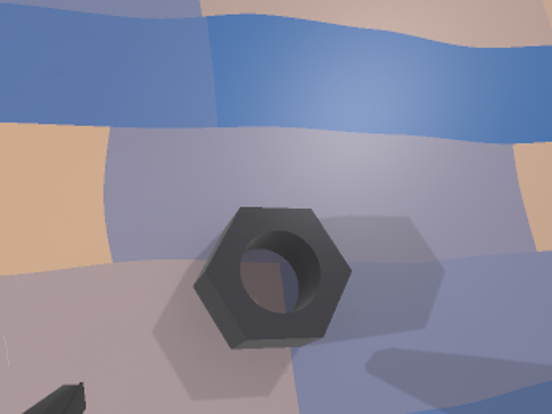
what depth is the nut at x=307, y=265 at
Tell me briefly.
About 16.6 cm.
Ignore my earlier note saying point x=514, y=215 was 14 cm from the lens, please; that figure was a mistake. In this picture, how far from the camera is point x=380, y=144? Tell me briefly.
Looks like 19.7 cm.
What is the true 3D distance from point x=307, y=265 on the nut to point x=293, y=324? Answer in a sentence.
It's about 1.9 cm.
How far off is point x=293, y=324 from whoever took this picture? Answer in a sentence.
Point x=293, y=324 sits about 15.2 cm away.
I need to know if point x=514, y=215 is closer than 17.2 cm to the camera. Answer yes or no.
No
